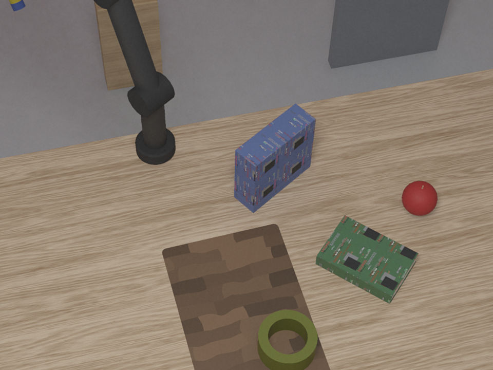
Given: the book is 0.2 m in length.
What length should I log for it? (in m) 0.2 m
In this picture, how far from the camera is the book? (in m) about 2.3 m
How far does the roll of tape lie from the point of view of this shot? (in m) about 2.2 m
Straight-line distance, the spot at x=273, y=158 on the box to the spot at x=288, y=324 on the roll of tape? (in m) about 0.4 m
